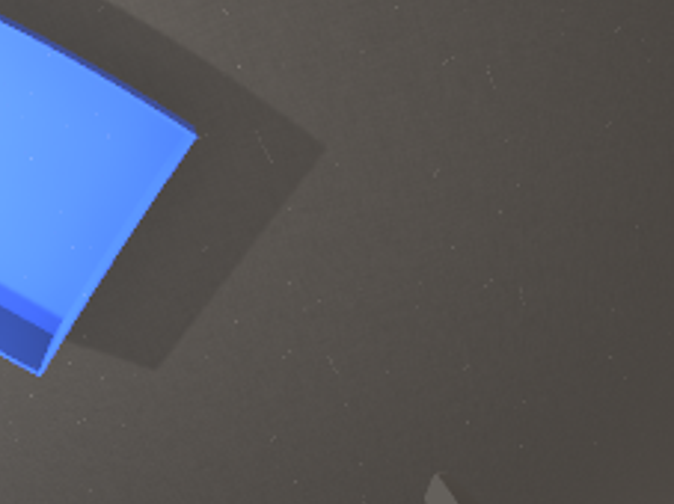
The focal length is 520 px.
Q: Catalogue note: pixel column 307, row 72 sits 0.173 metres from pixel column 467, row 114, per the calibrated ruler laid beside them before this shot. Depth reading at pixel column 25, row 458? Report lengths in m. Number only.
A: 0.523
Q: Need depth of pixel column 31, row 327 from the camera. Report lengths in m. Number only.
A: 0.463
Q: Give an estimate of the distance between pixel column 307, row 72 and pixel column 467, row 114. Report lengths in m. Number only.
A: 0.173
